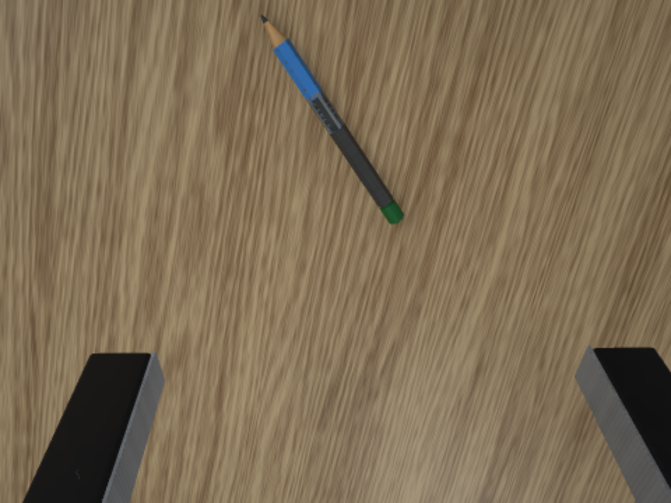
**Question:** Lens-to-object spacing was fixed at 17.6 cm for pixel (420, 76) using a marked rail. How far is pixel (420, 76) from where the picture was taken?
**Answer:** The depth is 17.6 cm.

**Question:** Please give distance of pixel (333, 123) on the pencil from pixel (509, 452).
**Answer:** I get 16.3 cm.

